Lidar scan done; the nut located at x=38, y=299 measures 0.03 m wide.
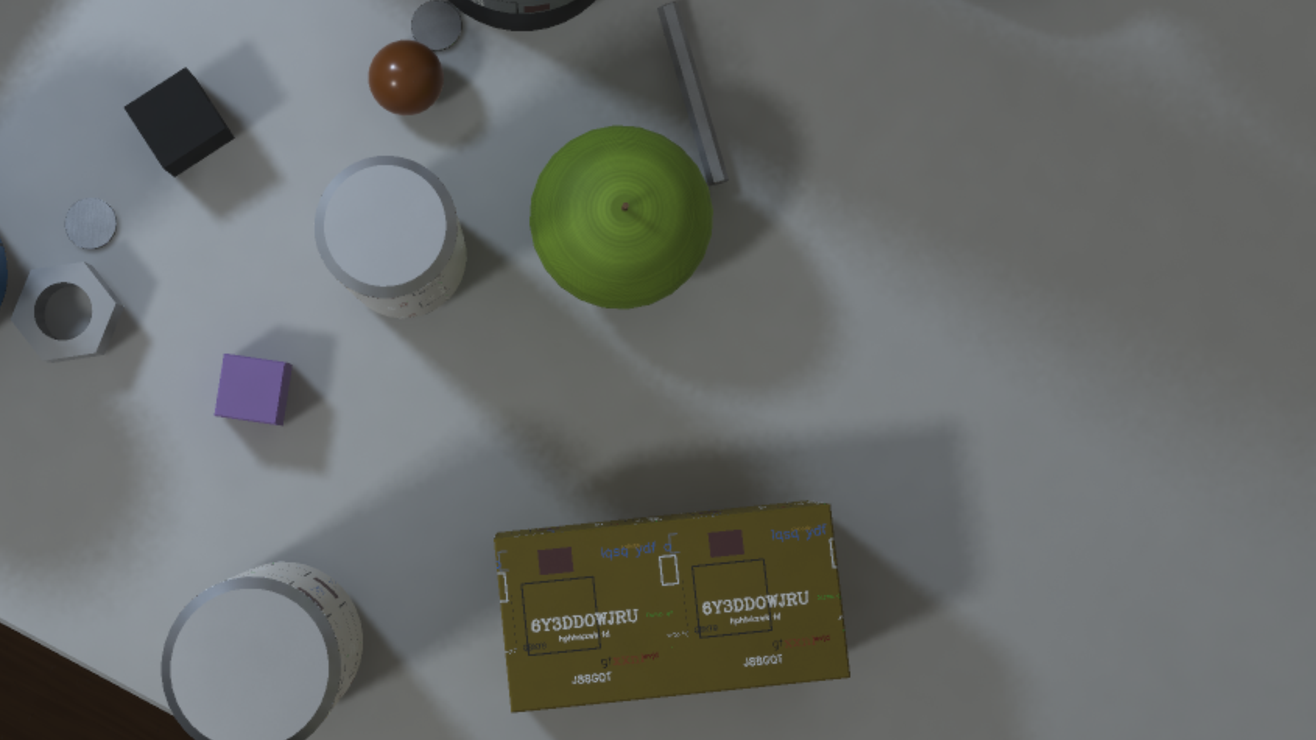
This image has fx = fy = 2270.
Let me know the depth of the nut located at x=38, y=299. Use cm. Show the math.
True size ≈ 3.0 cm, as given
Edges: (21, 293), (113, 332)
Apparent size = √((113 − 21)² + (332 − 293)²) = 100 px
Depth = focal length × true size / apparent size = 2270 × 3.0 / 100 = 68.1 cm
